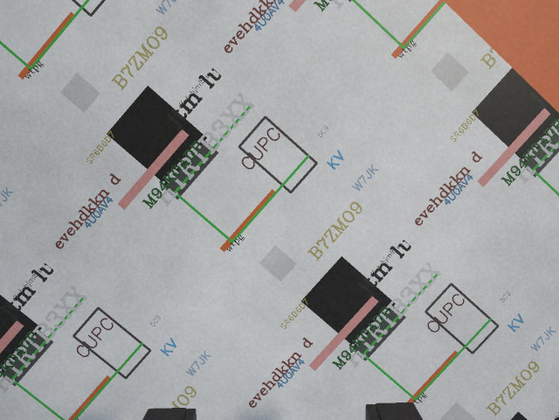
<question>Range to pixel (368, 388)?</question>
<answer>19.2 centimetres</answer>
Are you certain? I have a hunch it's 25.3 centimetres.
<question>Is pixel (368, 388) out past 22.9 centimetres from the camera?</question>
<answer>no</answer>
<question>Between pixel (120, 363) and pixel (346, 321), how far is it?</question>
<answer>7.1 centimetres</answer>
